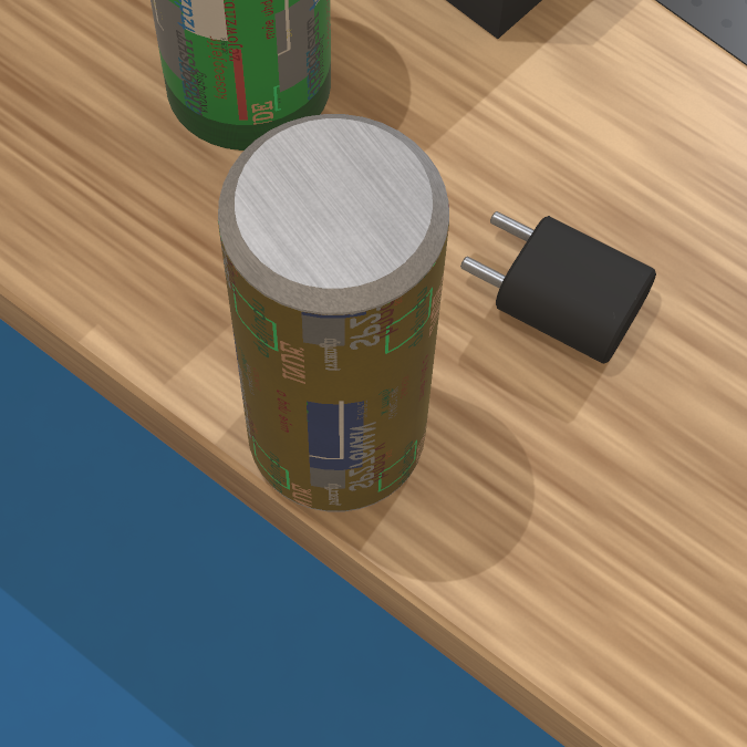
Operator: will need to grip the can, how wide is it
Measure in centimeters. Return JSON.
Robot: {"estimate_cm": 5}
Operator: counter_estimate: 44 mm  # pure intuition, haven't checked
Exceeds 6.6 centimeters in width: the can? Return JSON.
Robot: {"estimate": false}
